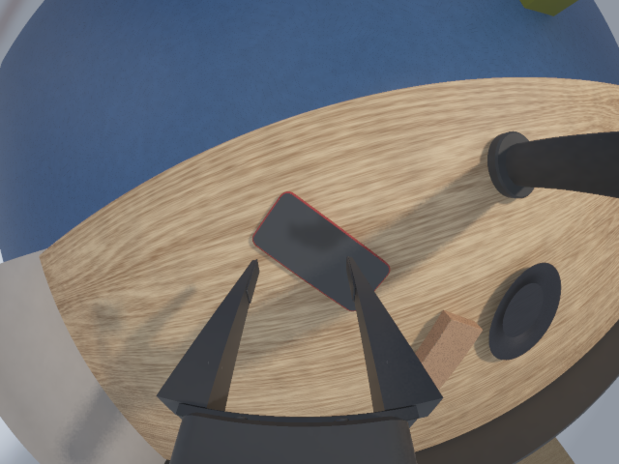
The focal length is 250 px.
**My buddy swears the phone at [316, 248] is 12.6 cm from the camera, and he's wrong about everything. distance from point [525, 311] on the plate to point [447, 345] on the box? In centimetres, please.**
17.2 cm.

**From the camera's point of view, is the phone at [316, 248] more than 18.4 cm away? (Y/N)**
Y.

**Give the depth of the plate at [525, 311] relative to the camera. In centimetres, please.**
28.2 cm.

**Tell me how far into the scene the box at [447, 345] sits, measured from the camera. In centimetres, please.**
27.1 cm.

